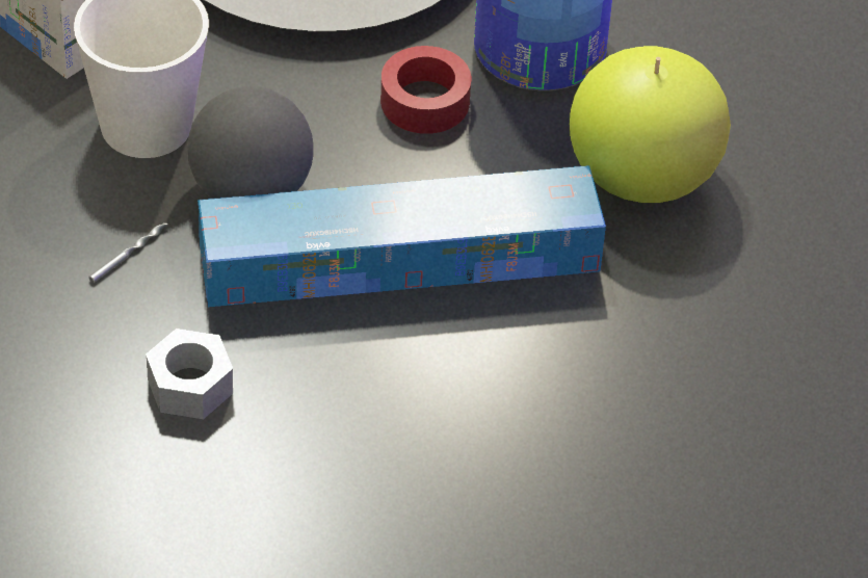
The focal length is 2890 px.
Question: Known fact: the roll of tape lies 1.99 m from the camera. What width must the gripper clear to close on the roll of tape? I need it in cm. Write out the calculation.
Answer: Depth ≈ 199.0 cm (given)
Endpoints: (380, 89), (470, 89)
Apparent span = 470 - 380 = 90 px
Real span = depth · apparent span / focal length = 199.0 · 90 / 2890 = 6.2 cm
